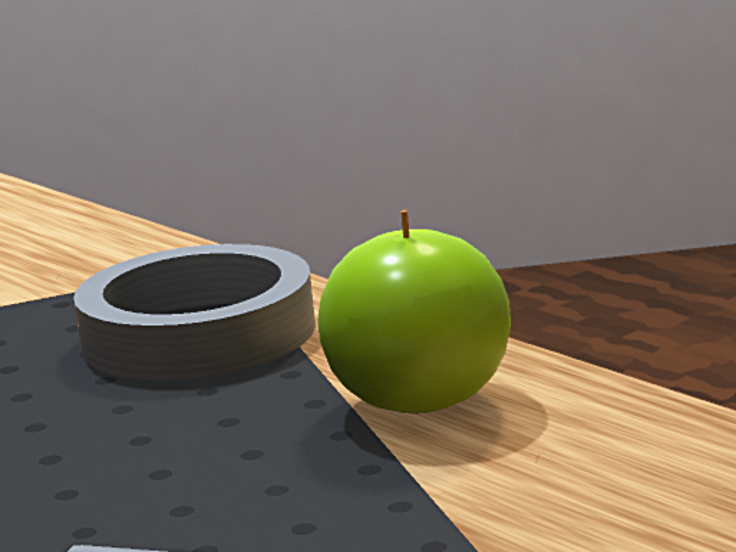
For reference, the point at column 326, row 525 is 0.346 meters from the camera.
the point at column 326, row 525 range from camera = 0.346 meters
